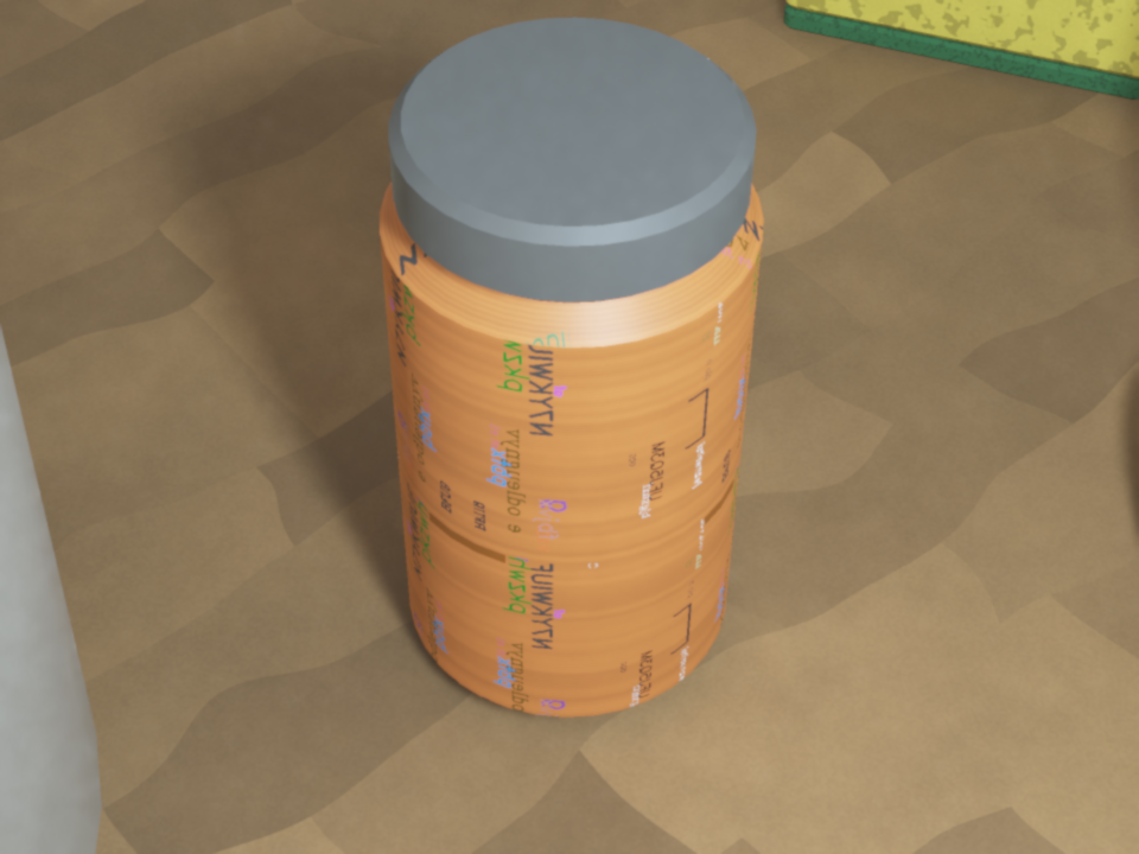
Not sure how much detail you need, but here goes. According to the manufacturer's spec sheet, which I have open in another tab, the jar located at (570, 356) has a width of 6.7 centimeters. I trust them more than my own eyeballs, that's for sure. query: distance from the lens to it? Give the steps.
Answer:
Real size ≈ 6.7 cm (given)
Edges: (390, 367), (749, 367)
Size in the image = 749 - 390 = 359 px
Focal length ≈ 1980 px
Distance = focal length · real size / size in the image = 1980 · 6.7 / 359 = 37.0 cm
